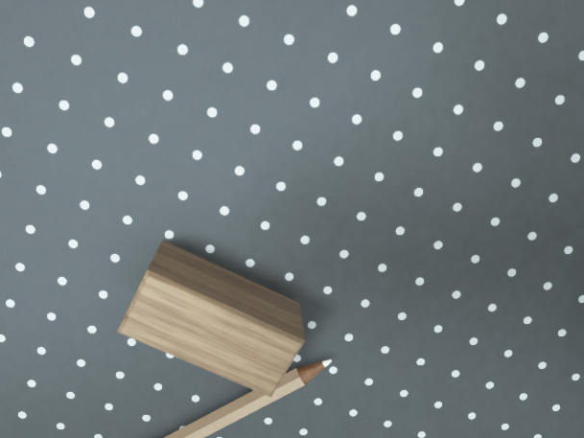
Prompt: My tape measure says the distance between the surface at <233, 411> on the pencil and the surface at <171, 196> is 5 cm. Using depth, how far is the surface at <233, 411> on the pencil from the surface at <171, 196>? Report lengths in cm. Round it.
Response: 5 cm

